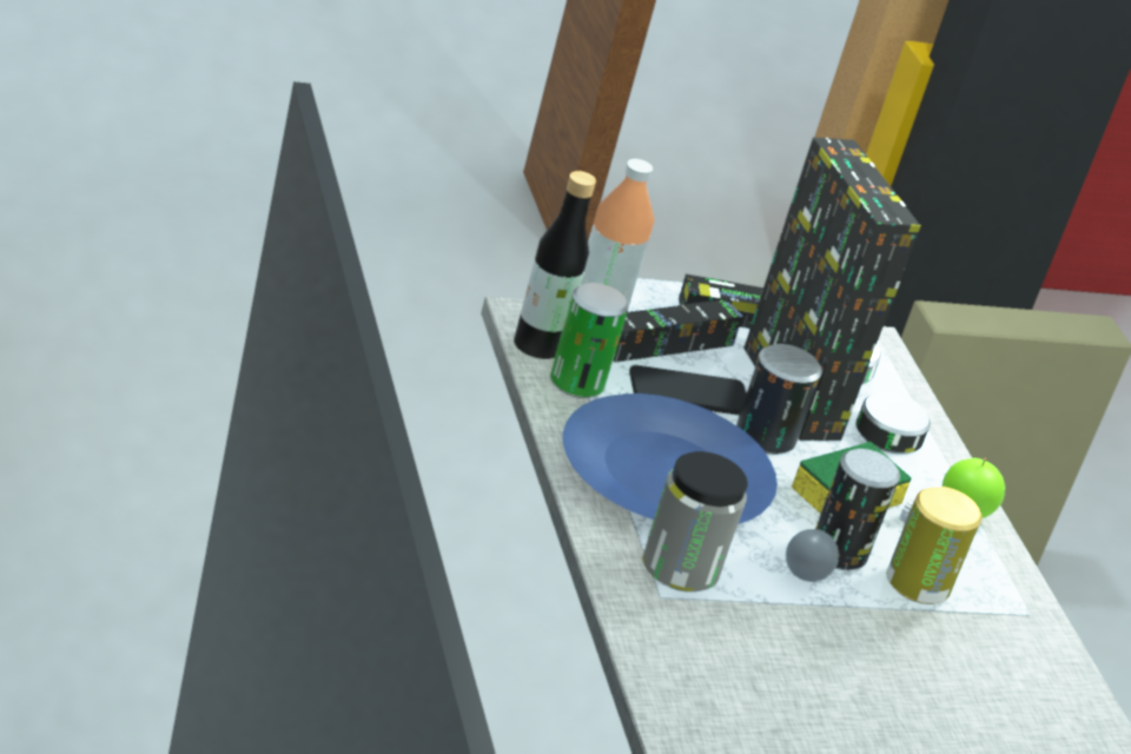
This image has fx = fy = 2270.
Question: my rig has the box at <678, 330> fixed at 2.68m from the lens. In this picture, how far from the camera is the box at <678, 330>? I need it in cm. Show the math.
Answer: Depth = 268.0 cm (given)
Answer: 268.0 cm
